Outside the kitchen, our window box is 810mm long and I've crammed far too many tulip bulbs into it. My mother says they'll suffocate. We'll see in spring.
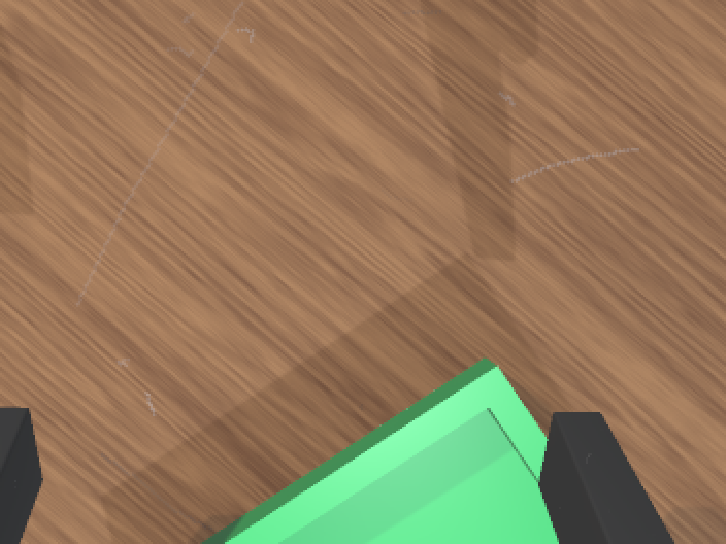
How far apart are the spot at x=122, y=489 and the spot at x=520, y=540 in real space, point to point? 99mm
